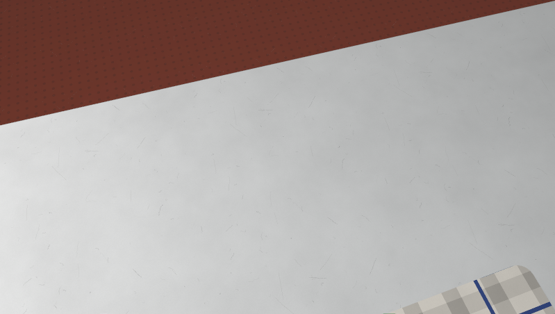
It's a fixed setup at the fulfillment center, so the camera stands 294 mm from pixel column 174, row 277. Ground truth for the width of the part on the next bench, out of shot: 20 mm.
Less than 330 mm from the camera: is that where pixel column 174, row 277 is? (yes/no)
Yes.
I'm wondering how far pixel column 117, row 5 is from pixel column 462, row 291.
~1423 mm.
